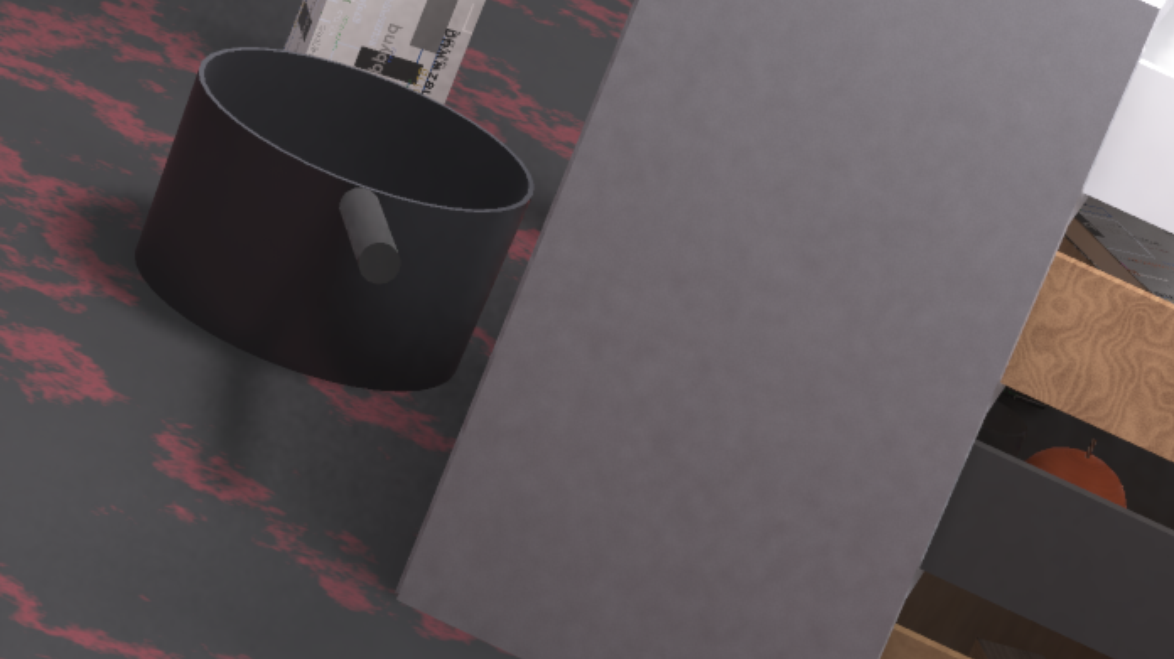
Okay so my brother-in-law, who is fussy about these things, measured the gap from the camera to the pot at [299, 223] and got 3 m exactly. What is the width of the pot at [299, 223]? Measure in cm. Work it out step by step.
Distance ≈ 300.0 cm (your figure)
Opposite edges: (168, 160), (493, 282)
Size in the image = √((493 − 168)² + (282 − 160)²) = 347 px
Focal length ≈ 5360 px
Real size = distance × size in the image / focal length = 300.0 × 347 / 5360 = 19.4 cm
